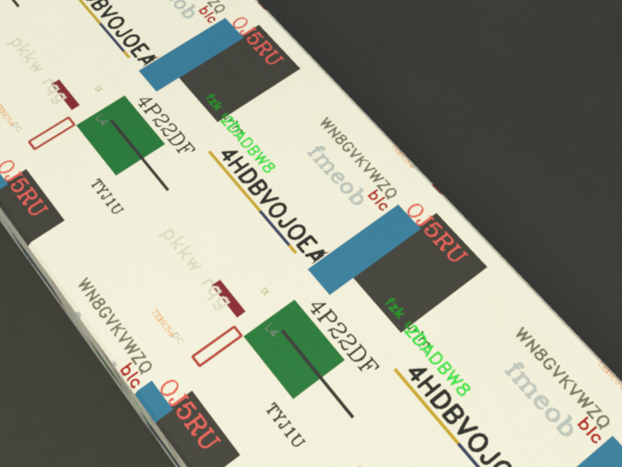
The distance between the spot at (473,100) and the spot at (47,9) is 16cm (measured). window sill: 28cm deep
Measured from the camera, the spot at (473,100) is 35cm away.
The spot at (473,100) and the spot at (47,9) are 16cm apart.
